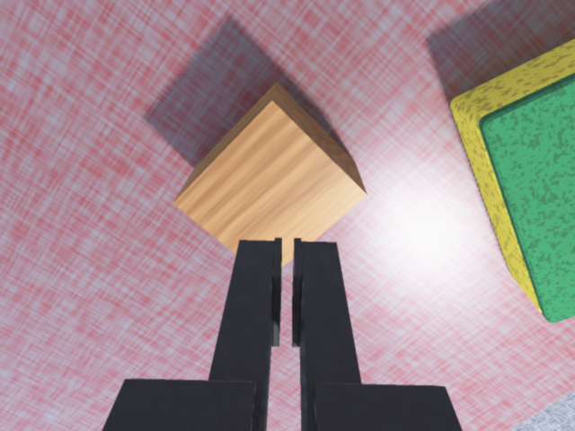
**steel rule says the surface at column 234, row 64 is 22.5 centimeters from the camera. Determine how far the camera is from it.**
22.5 centimeters

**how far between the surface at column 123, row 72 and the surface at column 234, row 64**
6.1 centimeters

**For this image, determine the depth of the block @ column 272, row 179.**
20.2 centimeters

